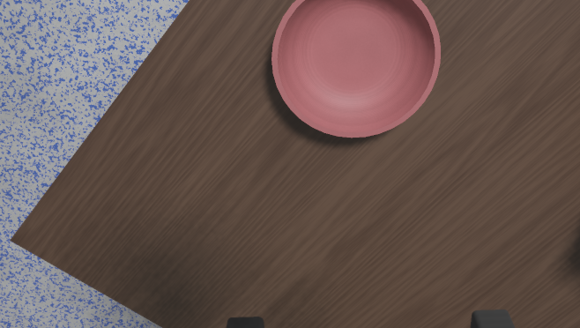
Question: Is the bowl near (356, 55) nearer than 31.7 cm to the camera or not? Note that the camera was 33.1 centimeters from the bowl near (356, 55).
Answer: no

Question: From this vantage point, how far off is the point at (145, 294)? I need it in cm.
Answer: 42.6 cm

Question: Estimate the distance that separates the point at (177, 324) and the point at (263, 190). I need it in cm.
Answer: 13.9 cm

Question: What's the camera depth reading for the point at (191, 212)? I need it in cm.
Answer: 39.1 cm

